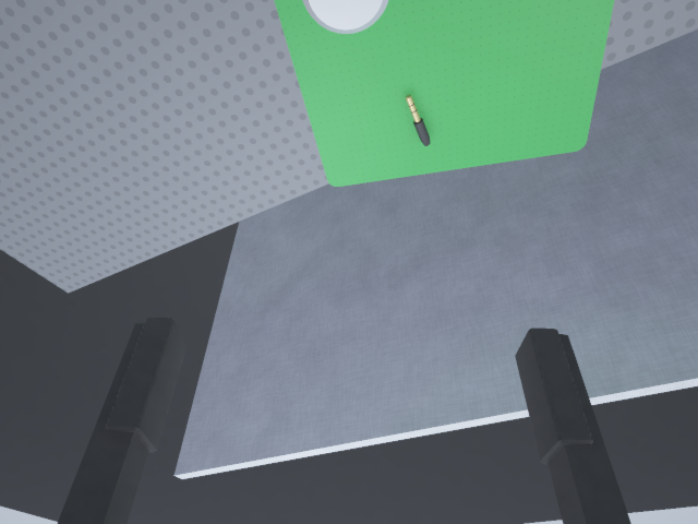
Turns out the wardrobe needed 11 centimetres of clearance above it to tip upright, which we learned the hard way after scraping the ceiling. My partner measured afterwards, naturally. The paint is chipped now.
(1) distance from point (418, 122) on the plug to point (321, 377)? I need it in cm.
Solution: 45.7 centimetres
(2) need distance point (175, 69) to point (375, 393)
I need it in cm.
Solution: 50 centimetres
